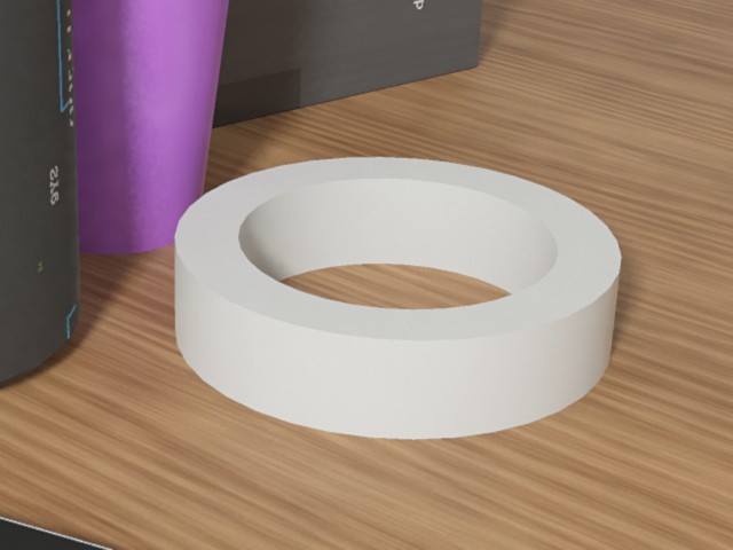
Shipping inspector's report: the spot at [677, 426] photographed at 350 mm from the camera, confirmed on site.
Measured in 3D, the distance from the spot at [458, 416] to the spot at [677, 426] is 44 mm.
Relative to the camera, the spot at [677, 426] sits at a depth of 350 mm.
